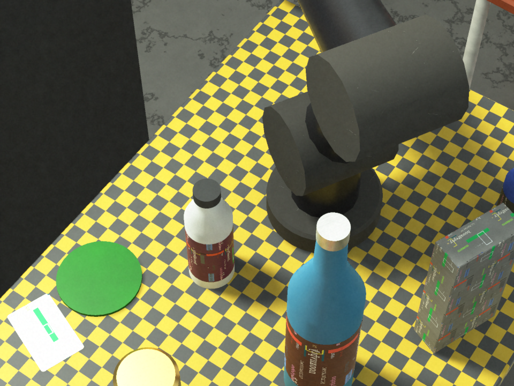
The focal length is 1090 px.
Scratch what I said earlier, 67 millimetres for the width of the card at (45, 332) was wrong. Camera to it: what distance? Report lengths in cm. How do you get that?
Real size ~ 5.3 cm
Edges: (25, 345), (65, 319)
Apparent size = sqrt((65 - 25)**2 + (345 - 319)**2) = 48 px
Depth = focal length * real size / apparent size = 1090 * 5.3 / 48 = 120.4 cm
